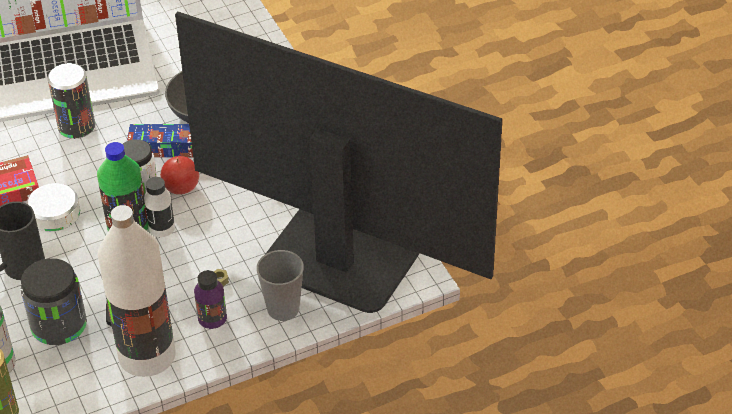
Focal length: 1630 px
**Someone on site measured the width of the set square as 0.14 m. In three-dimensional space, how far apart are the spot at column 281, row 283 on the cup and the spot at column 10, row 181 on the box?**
0.56 m

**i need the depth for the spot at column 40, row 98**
2.89 m

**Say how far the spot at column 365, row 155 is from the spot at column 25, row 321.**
0.6 m

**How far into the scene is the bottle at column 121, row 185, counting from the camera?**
2.57 m

